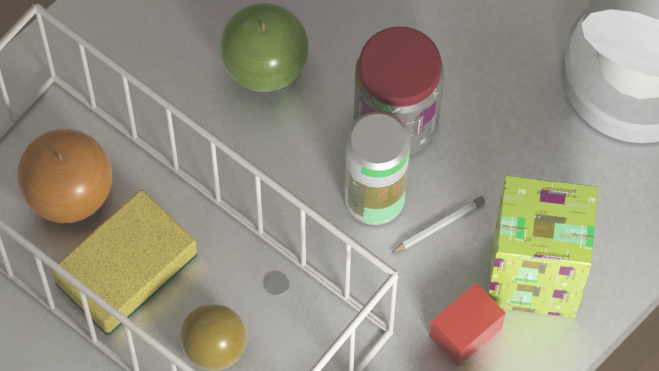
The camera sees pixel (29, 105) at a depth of 7.1 feet.
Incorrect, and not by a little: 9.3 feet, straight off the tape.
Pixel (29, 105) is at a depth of 9.3 feet.
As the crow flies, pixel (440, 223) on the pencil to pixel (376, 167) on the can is 0.6 feet.
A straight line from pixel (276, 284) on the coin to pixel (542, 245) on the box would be 1.1 feet long.
